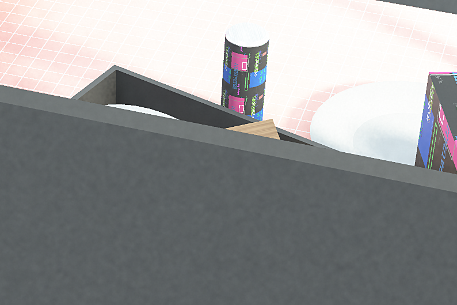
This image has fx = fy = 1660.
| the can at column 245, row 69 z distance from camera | 2 m |
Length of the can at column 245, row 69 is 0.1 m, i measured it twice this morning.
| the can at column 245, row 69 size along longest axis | 0.1 m |
